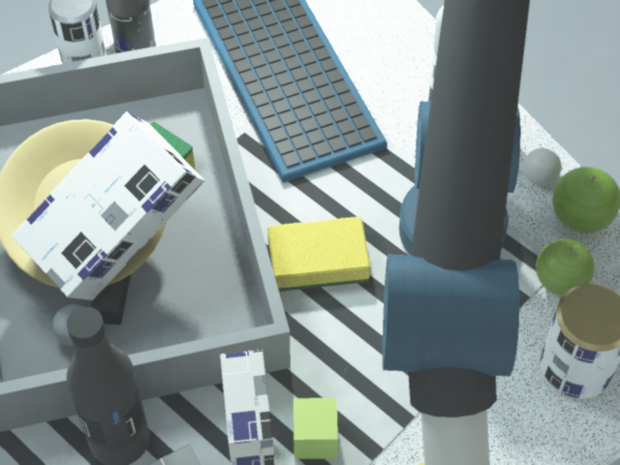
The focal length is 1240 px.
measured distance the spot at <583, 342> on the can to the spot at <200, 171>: 484 mm
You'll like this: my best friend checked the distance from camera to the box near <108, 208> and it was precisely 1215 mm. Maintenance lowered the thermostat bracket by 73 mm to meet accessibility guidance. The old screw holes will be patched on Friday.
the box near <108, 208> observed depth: 1215 mm
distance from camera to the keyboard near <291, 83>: 1459 mm
